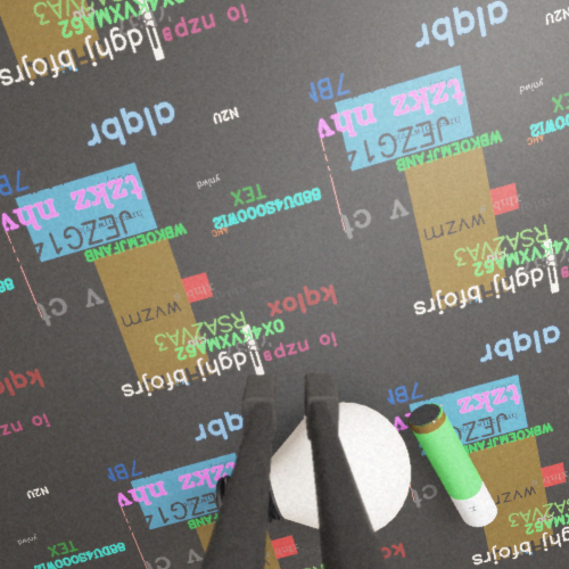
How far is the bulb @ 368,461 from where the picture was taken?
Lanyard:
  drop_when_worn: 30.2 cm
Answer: Around 17.3 cm
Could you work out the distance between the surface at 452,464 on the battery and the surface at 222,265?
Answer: Around 14.8 cm
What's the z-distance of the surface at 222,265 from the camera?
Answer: Around 20.9 cm
